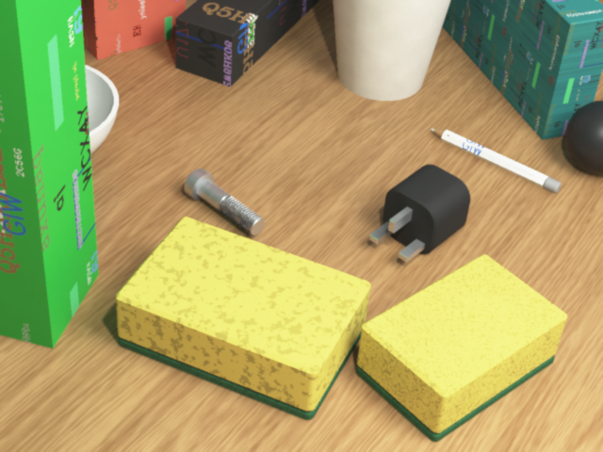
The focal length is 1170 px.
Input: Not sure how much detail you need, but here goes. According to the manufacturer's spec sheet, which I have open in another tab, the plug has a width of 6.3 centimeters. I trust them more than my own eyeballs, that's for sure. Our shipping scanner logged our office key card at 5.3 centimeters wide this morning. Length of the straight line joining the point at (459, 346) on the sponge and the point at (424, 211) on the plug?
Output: Straight line: 12.9 centimeters.
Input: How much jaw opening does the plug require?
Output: That's given as 6.3 centimeters.
